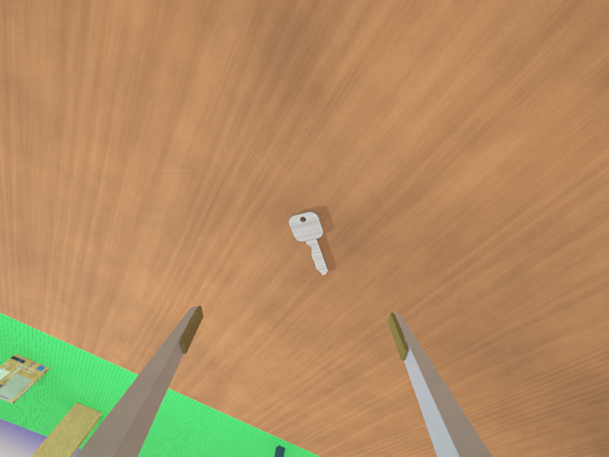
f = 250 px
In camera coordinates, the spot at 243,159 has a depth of 149 mm.
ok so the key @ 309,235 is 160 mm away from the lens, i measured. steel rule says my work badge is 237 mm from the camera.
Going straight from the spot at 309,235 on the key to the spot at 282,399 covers 217 mm.
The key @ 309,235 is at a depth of 160 mm.
